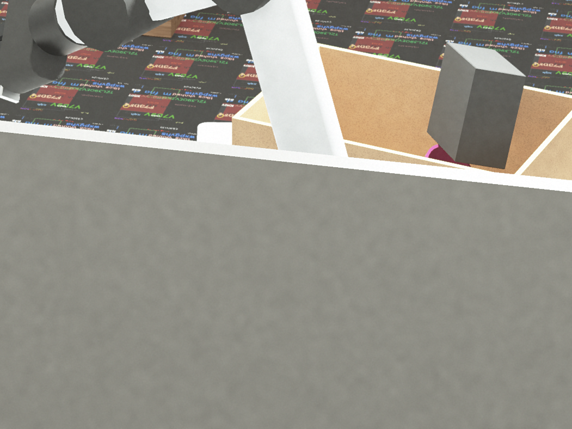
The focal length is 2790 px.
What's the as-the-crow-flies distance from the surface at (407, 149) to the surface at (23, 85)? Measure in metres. Approximately 0.47m.
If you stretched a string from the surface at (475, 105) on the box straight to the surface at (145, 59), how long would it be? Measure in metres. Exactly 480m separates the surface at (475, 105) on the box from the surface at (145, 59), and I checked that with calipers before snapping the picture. It looks closer to 2.29m, so I'd double-check that 480m.
